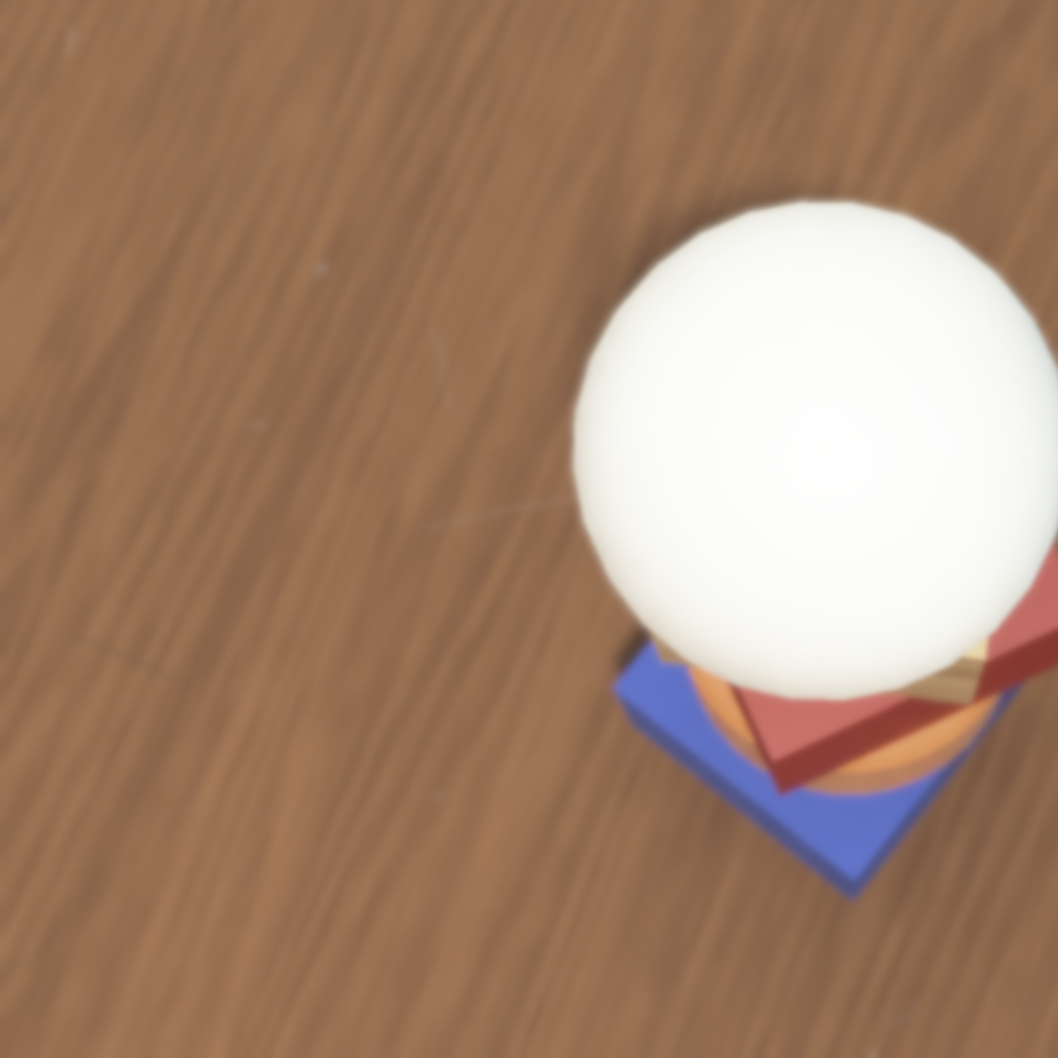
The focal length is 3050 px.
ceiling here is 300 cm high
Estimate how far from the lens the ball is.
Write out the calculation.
Real span ≈ 4.1 cm
Edges: (633, 294), (1011, 609)
Span in pixels = √((1011 − 633)² + (609 − 294)²) = 492 px
Depth = focal length × real span ÷ span in pixels = 3050 × 4.1 ÷ 492 = 25.4 cm
